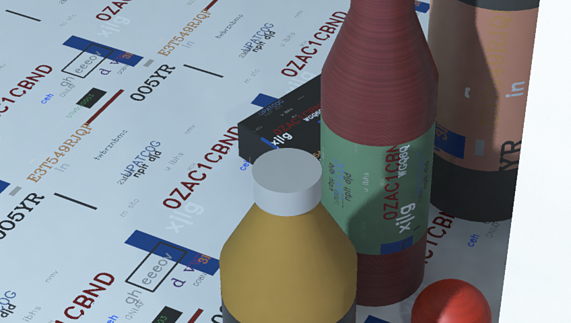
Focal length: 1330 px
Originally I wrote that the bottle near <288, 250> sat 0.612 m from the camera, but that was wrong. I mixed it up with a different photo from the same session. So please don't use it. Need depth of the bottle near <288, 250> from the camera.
0.573 m
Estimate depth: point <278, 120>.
0.832 m
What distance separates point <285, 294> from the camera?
0.577 m
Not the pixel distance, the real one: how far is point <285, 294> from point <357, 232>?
0.142 m
